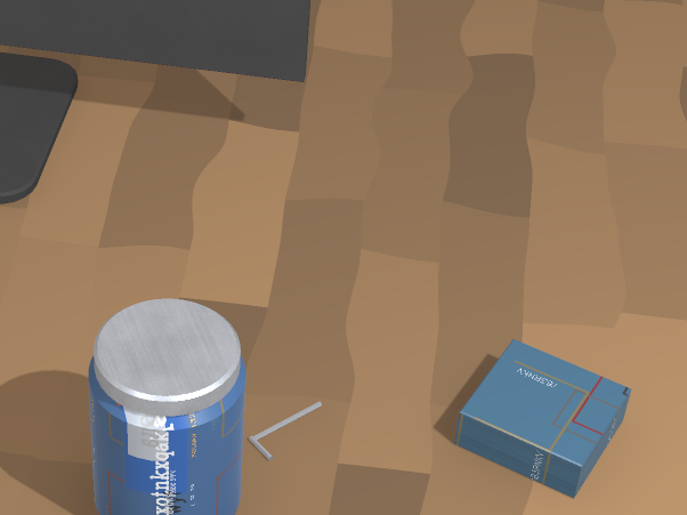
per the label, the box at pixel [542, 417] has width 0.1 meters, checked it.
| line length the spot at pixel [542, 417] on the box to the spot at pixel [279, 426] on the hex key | 0.19 meters |
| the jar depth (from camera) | 1.05 meters |
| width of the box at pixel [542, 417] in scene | 0.1 meters |
